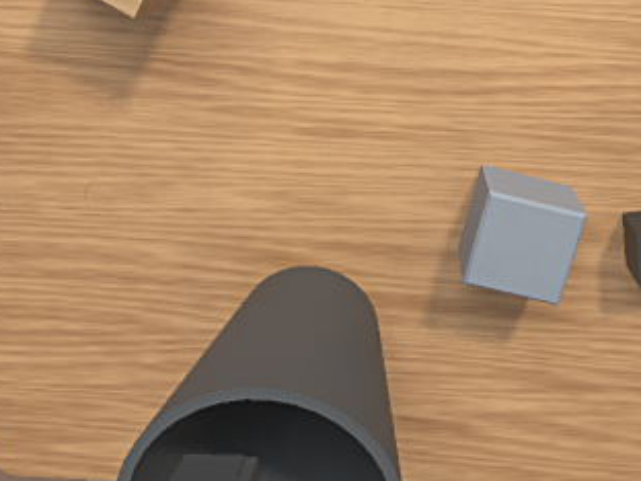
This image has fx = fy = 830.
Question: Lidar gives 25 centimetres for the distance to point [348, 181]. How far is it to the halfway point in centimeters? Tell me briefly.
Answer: It works out to 12.5 centimetres.

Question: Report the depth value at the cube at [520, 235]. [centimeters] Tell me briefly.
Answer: 22.1 centimetres from the camera.

